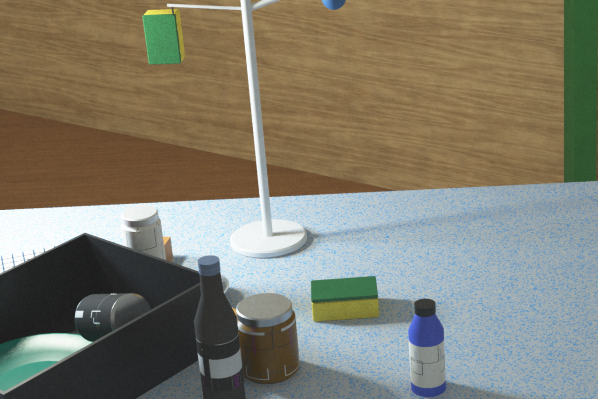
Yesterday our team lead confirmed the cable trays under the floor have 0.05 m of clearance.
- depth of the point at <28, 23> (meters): 5.49
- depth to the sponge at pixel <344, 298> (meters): 2.13
